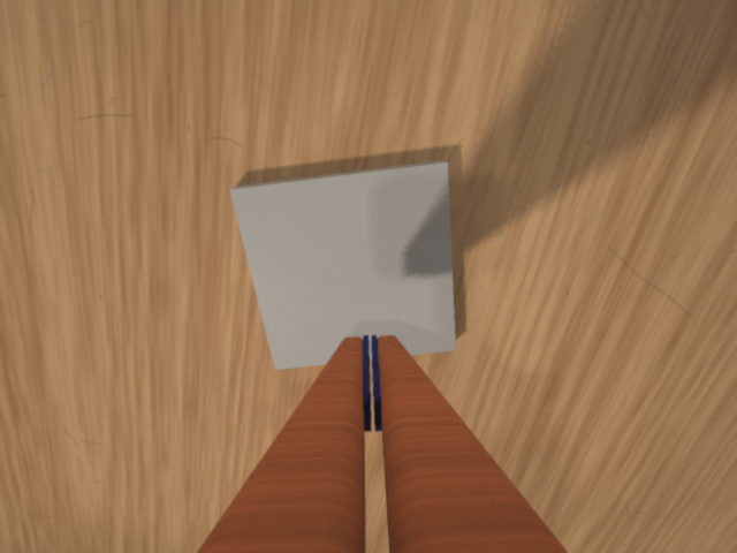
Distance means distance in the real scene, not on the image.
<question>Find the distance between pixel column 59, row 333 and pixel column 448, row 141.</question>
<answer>14.5 centimeters.</answer>
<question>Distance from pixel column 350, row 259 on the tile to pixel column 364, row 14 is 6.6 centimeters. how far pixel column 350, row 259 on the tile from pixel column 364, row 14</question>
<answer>6.6 centimeters.</answer>
